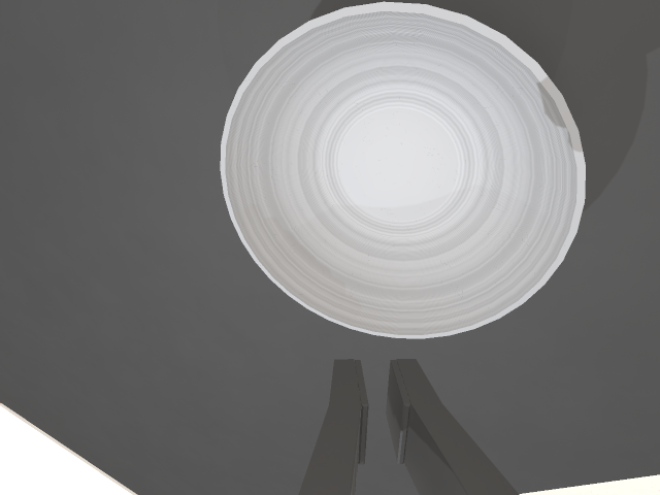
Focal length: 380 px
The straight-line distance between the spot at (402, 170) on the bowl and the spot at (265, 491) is 582 mm.
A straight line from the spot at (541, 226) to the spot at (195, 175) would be 240 mm long.
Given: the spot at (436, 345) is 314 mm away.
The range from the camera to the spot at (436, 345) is 314 mm.
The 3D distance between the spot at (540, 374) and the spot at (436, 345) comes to 81 mm.
